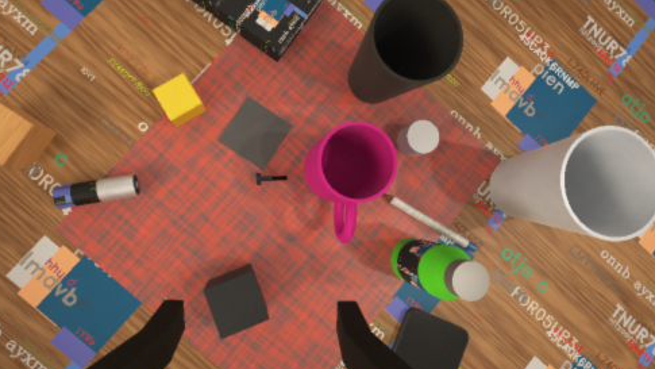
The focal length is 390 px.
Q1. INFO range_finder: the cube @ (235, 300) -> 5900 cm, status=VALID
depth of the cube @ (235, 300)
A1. 5900 cm can't be right. It looks like about 33.4 cm.

